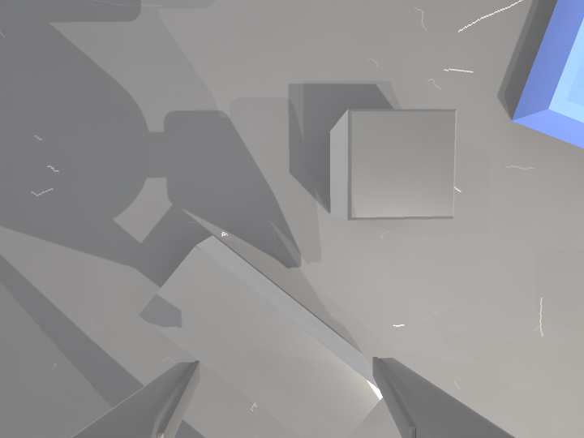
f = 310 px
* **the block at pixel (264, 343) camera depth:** 119mm.
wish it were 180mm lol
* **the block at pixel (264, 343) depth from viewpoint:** 119mm.
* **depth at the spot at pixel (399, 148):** 108mm.
